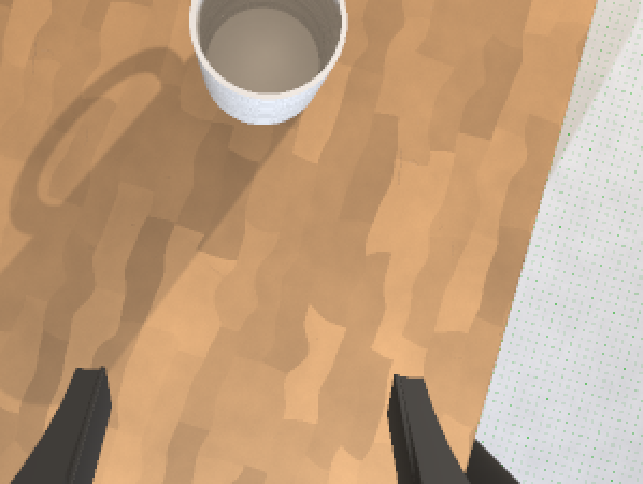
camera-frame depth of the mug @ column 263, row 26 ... 44 cm
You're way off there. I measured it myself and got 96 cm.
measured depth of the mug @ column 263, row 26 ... 96 cm
